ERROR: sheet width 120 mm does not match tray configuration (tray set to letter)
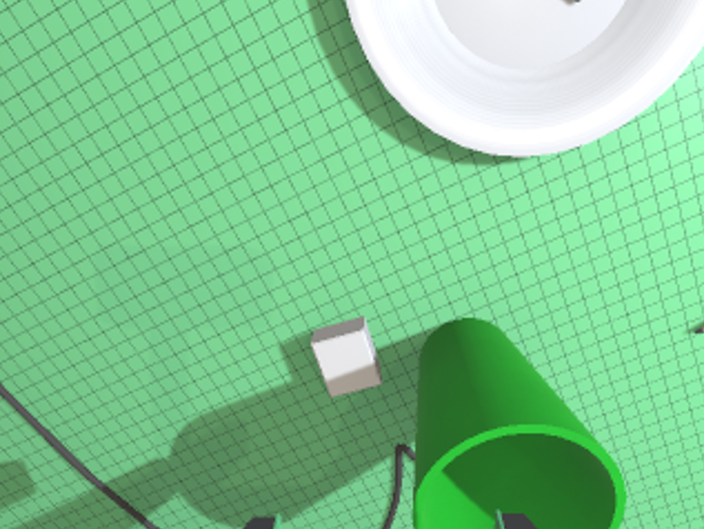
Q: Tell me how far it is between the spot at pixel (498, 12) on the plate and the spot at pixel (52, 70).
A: 175 mm.
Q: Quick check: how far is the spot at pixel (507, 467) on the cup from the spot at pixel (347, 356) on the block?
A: 85 mm.
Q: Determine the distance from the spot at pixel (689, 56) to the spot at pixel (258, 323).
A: 205 mm.
